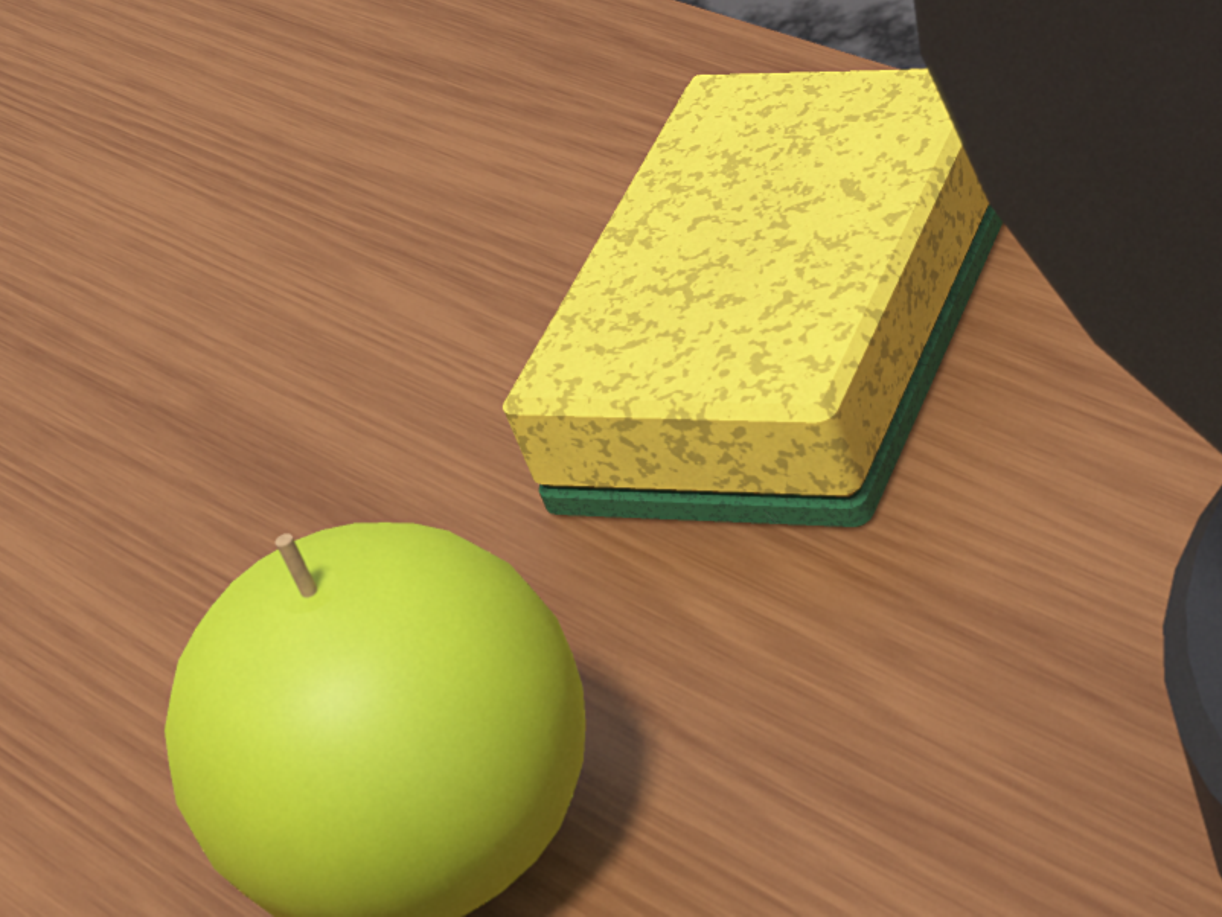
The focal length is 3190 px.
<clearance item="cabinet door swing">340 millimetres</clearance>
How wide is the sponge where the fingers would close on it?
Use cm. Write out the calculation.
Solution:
Distance ≈ 54.2 cm
Edge pixels: (603, 231), (933, 377)
Apparent size = √((933 - 603)² + (377 - 231)²) = 361 px
Physical size = distance × apparent size / focal length = 54.2 × 361 / 3190 = 6.1 cm
